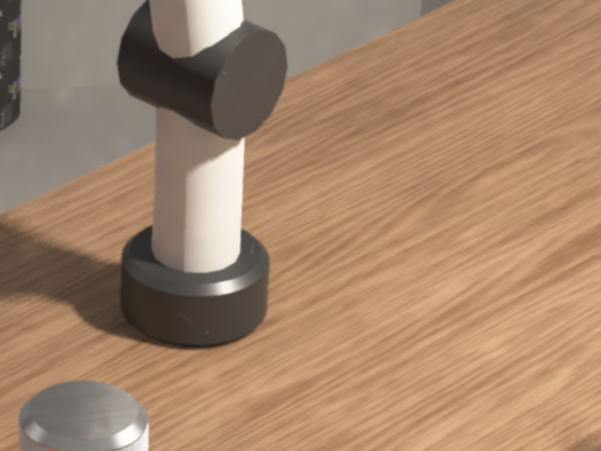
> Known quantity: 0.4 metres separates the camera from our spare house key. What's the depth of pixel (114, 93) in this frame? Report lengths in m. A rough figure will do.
3.5
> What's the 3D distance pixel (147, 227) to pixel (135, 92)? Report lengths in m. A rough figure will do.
0.1
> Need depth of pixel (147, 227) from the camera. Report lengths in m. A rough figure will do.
2.1
